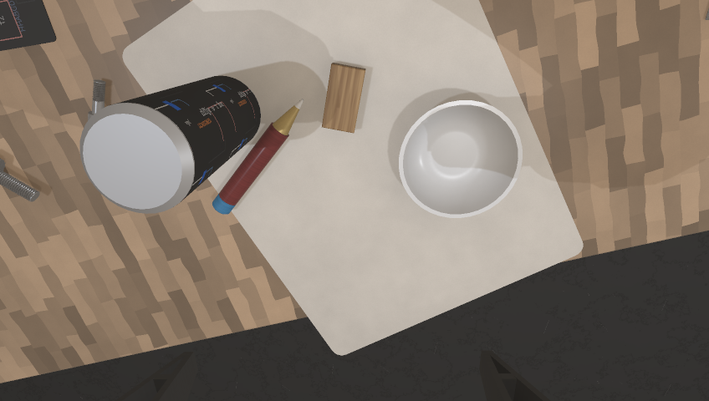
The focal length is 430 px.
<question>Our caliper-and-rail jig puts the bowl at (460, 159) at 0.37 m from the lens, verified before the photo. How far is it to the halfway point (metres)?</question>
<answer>0.185</answer>
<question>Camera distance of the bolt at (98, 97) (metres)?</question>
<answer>0.359</answer>
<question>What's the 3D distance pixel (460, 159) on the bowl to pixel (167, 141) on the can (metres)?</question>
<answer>0.241</answer>
